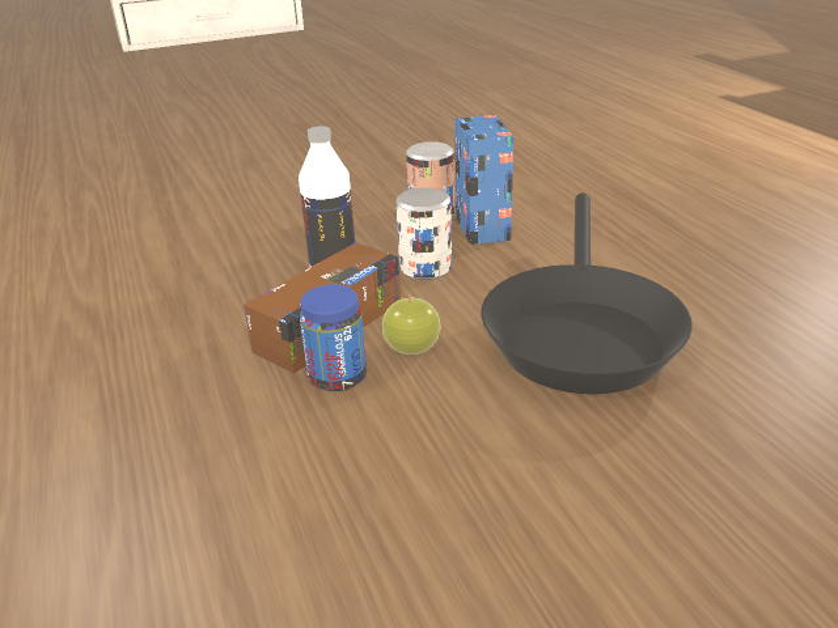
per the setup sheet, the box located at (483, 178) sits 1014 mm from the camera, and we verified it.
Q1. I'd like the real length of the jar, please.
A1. about 105 mm

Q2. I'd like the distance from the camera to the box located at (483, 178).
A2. 1014 mm

